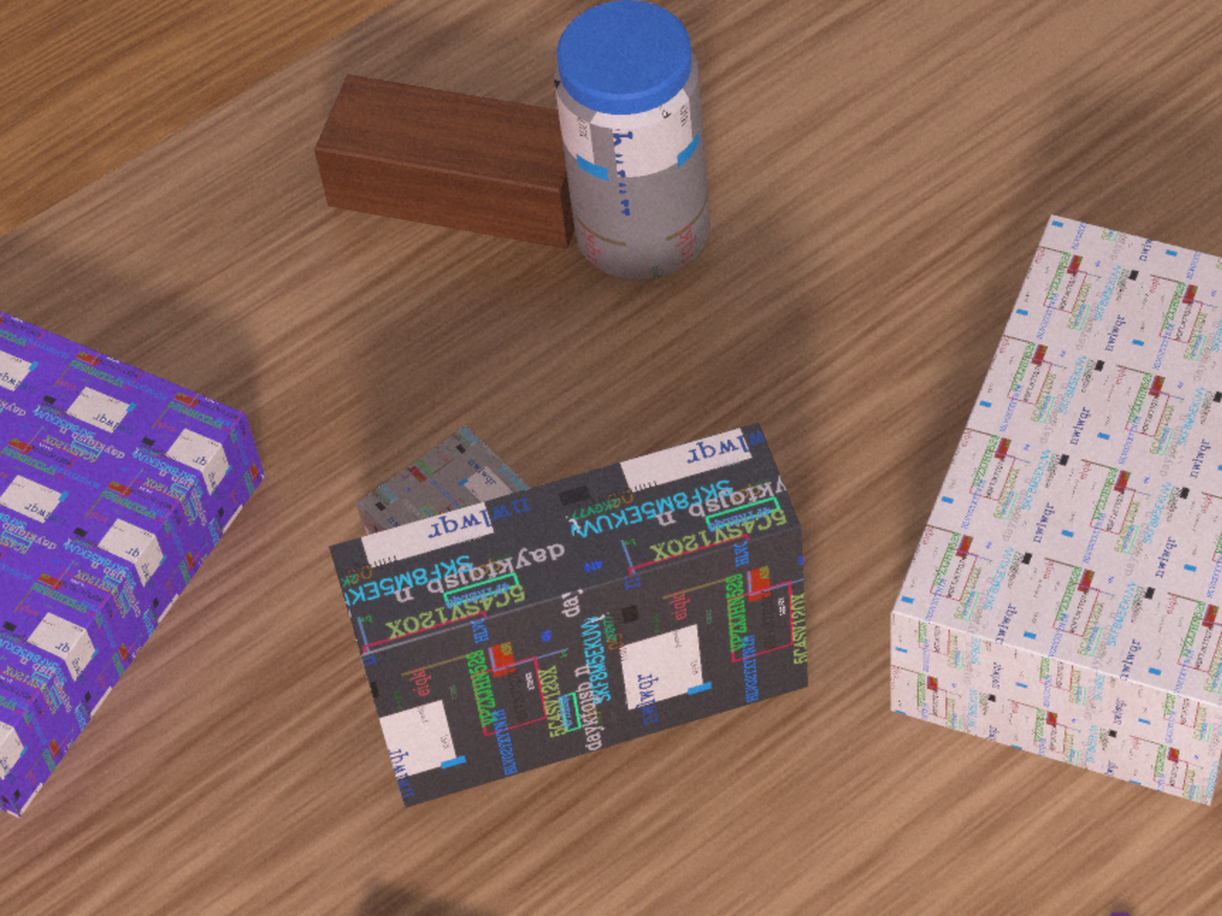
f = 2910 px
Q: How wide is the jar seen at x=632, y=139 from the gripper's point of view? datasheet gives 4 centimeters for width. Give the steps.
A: Physical size = 4.0 cm (as stated)
So the width is 4.0 cm.
